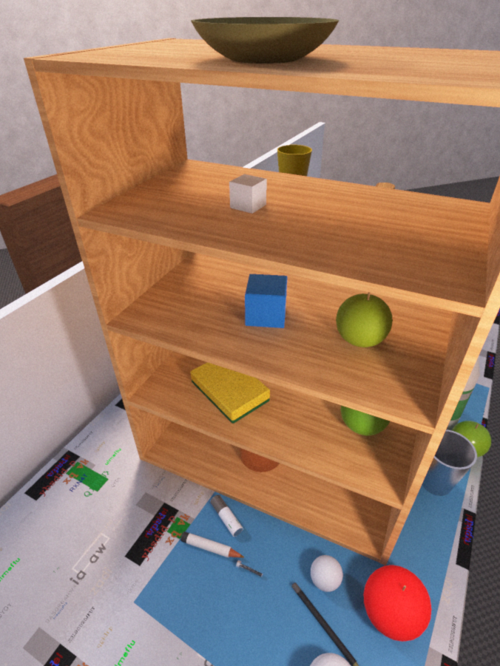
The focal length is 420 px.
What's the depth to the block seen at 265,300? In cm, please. ~51.2 centimeters
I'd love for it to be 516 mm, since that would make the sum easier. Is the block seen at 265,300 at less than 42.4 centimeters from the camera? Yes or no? no
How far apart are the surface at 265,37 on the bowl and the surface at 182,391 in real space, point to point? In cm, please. ~47.6 centimeters
